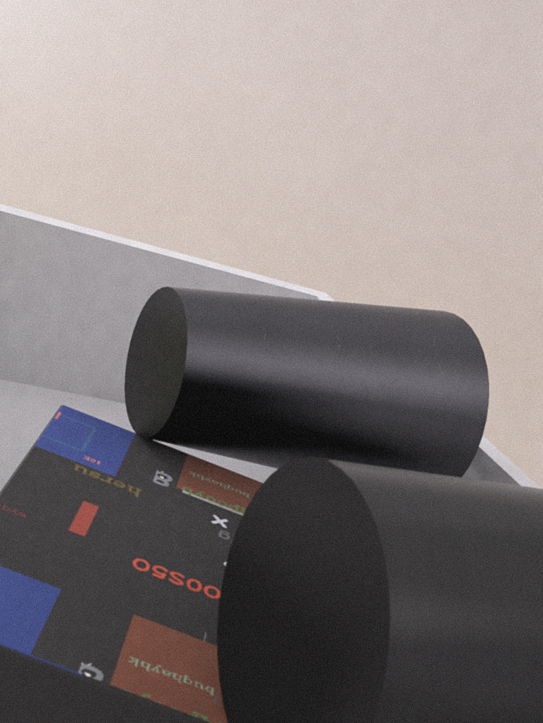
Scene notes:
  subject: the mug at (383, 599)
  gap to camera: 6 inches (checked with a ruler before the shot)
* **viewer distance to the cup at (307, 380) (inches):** 11
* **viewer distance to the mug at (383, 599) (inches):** 6
